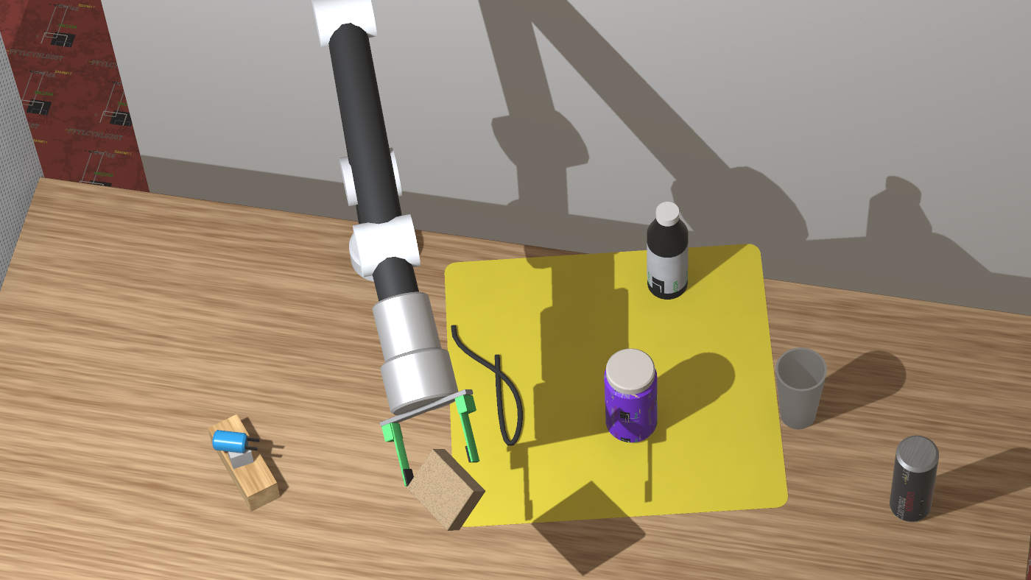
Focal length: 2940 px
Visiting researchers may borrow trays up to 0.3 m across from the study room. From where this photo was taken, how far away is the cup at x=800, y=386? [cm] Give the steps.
Actual size: about 5.6 cm
Edges: (778, 388), (822, 388)
Apparent size = 822 - 778 = 44 px
Distance from the camera = focal length * actual size / apparent size = 2940 * 5.6 / 44 = 374.2 cm
